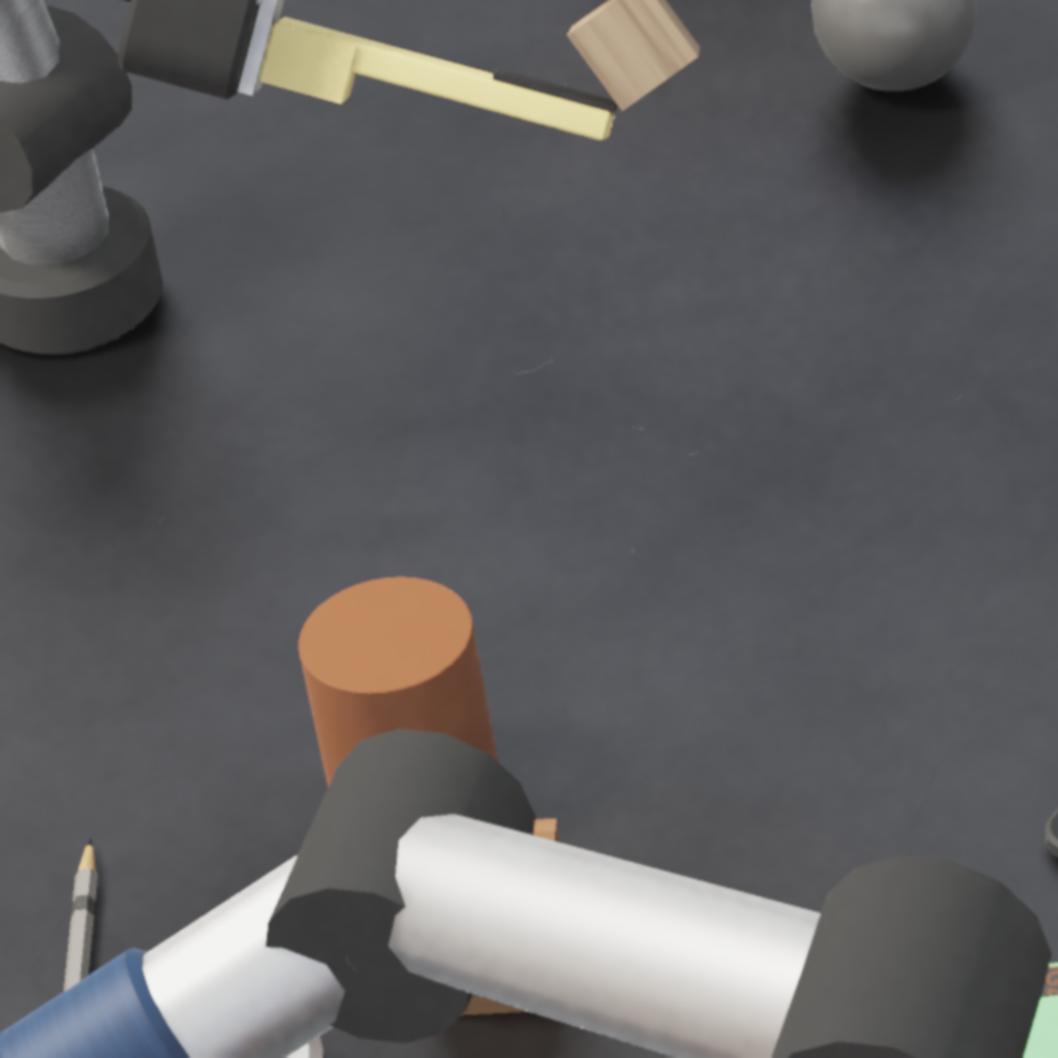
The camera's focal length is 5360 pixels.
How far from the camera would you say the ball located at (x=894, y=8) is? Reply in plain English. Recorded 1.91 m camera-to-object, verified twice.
The distance from the camera to the ball located at (x=894, y=8) is 1.91 m.
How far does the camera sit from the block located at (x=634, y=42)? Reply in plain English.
The block located at (x=634, y=42) has a depth from the camera of 1.63 m.
